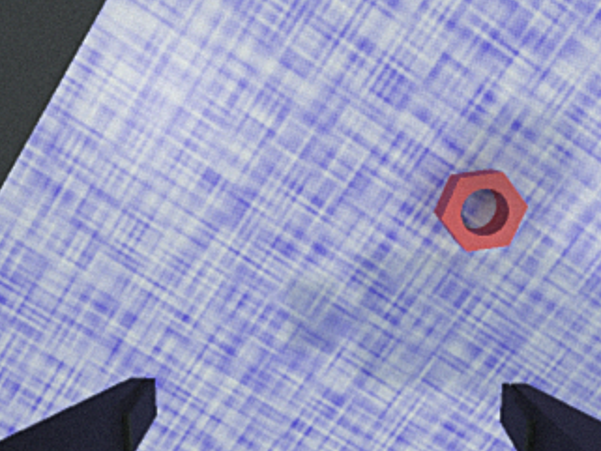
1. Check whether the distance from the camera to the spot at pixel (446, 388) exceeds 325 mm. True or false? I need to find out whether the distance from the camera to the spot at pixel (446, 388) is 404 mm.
false
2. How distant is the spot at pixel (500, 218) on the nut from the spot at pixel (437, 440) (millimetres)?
approximately 116 mm
